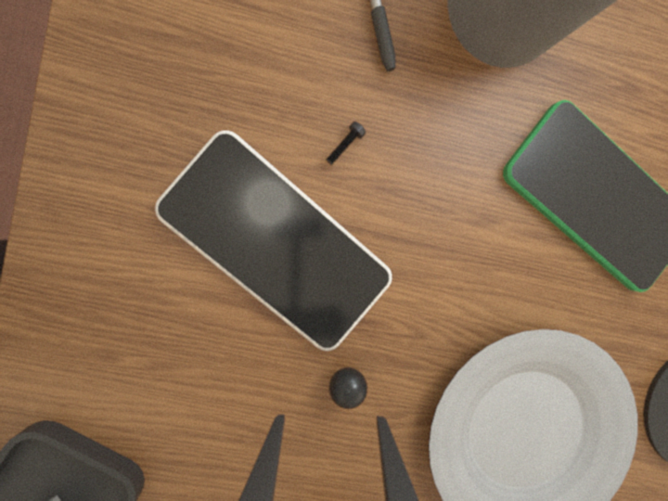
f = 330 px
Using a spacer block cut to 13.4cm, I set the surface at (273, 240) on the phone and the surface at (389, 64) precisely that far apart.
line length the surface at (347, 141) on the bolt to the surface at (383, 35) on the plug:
6.9cm
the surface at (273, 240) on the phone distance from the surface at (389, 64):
13.4cm
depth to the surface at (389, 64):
21cm
